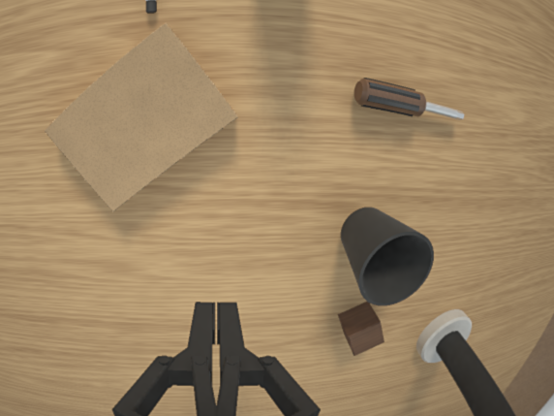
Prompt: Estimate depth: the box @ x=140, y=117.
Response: Approx. 22.8 cm.

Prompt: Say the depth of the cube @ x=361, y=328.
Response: Approx. 34.4 cm.

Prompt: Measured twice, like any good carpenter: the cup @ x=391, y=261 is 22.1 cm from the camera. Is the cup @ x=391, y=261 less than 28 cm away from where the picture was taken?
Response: Yes.

